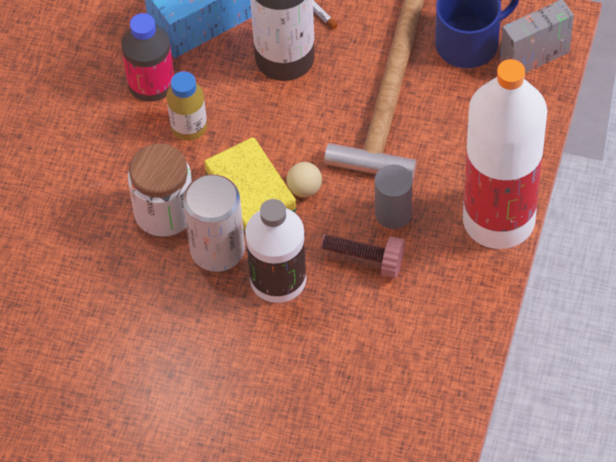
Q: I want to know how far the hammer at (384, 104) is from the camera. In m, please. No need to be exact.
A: 2.9 m
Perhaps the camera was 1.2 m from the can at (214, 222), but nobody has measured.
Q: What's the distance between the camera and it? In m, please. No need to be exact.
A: 2.7 m
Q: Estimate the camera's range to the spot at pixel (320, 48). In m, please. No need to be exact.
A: 3 m
